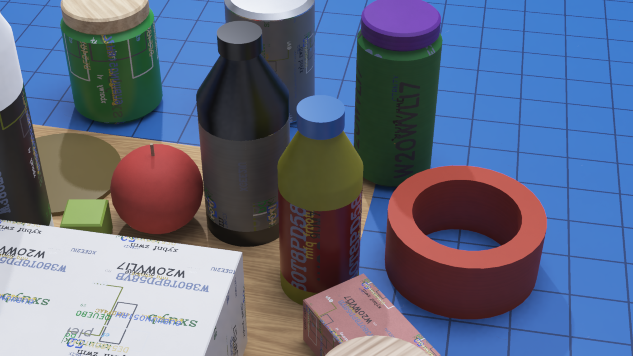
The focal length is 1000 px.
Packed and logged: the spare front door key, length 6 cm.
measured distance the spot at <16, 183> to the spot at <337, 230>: 21 cm
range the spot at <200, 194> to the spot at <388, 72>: 16 cm
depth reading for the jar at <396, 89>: 73 cm
